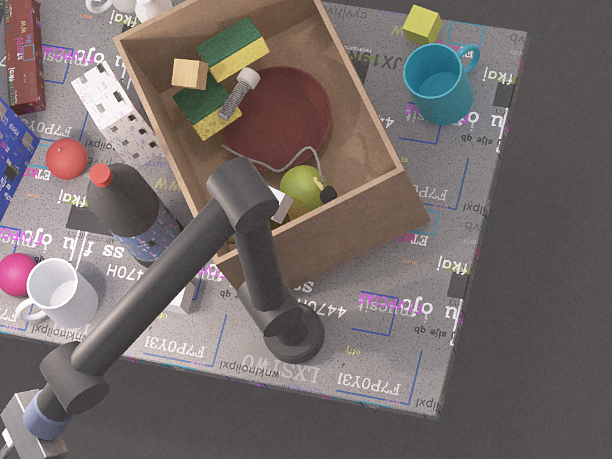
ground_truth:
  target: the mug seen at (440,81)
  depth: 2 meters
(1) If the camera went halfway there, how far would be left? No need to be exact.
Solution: 1 meter
